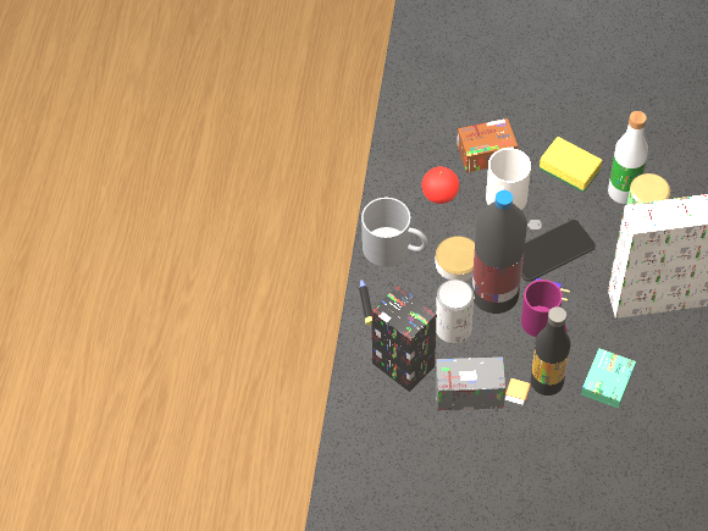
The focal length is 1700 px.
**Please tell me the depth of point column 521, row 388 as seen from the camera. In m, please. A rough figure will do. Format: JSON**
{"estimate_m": 3}

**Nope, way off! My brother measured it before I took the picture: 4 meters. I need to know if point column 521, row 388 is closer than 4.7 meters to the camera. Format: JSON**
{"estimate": true}

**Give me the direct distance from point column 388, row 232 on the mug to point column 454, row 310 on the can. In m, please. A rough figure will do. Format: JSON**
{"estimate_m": 0.4}

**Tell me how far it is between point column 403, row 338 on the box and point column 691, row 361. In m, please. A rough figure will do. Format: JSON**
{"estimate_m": 0.7}

